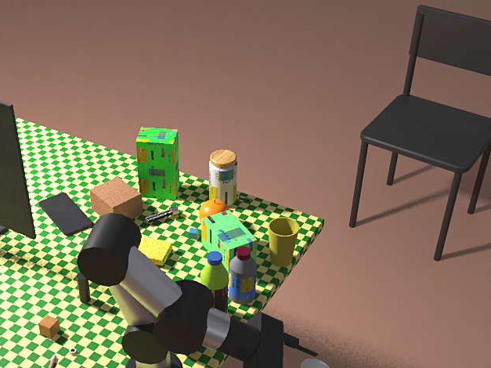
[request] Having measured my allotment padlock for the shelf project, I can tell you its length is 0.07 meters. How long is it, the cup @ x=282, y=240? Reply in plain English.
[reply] Maybe 0.11 meters.
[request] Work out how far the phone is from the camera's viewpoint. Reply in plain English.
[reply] The camera is 1.9 meters from the phone.
